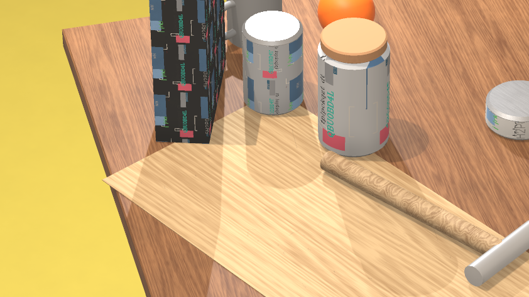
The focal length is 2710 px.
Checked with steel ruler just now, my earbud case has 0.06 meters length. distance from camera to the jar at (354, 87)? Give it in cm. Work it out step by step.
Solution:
True span ≈ 16.8 cm
Edges: (354, 17), (354, 157)
Span in pixels = 157 − 17 = 140 px
Depth = focal length × true span ÷ span in pixels = 2710 × 16.8 ÷ 140 = 325.2 cm
